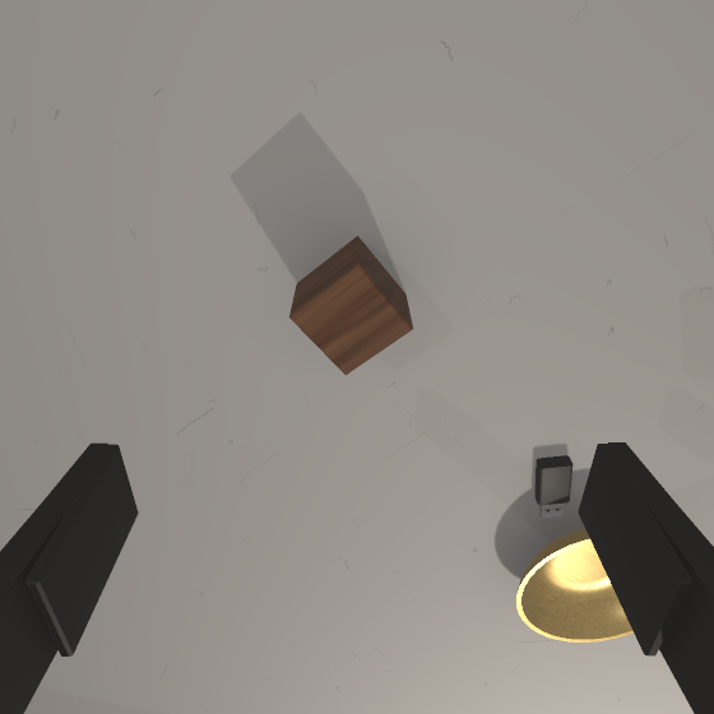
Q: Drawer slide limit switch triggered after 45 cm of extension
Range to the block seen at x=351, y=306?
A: approx. 20.5 cm
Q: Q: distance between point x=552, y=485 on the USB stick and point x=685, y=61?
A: approx. 20 cm
